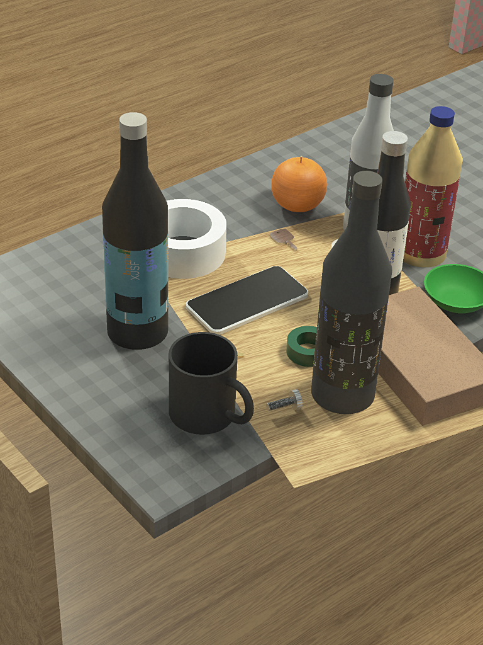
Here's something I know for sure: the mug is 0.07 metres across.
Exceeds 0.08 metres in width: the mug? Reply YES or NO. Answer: NO
